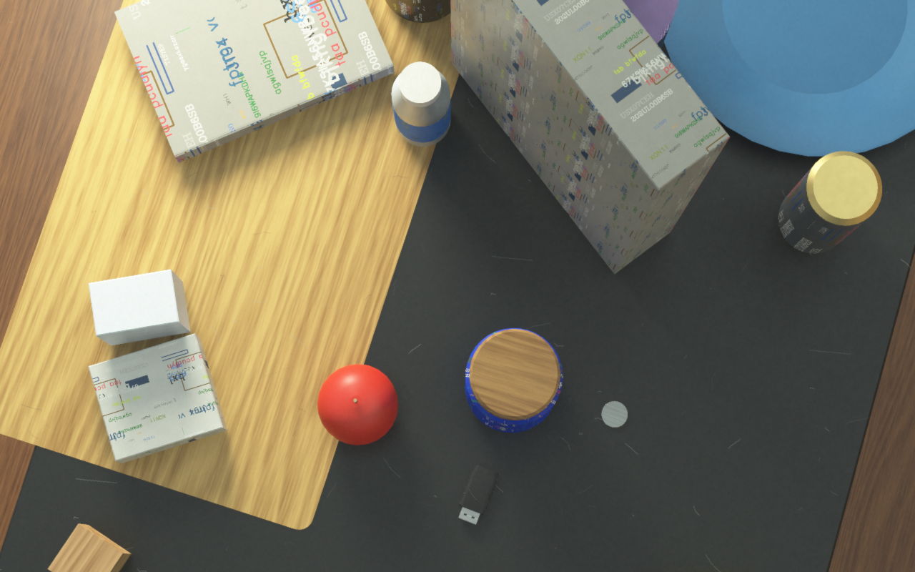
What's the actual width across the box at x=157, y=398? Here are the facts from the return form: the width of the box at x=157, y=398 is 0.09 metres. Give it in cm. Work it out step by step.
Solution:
Physical size ≈ 9.0 cm (given)
There's nothing to calculate: the width is 9.0 cm.
